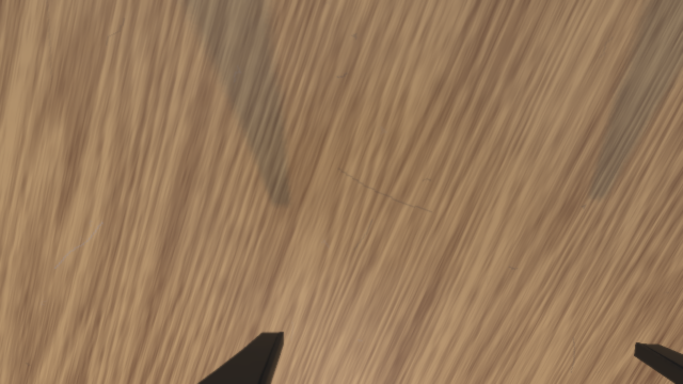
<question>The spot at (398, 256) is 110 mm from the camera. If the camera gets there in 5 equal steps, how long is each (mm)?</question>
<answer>22 mm.</answer>
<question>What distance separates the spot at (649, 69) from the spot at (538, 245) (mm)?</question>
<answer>60 mm.</answer>
